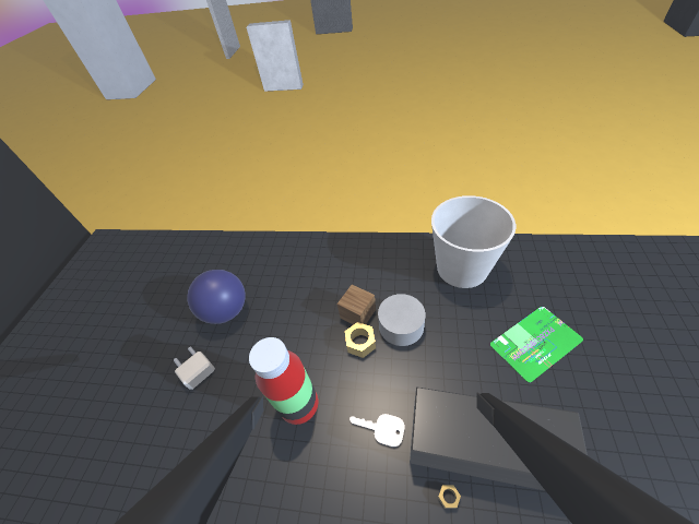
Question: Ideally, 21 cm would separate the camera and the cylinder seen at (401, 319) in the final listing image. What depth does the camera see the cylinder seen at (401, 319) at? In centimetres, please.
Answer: The camera sees the cylinder seen at (401, 319) at a depth of 39 cm.

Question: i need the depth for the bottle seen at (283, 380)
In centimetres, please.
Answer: The bottle seen at (283, 380) has a depth from the camera of 29 cm.

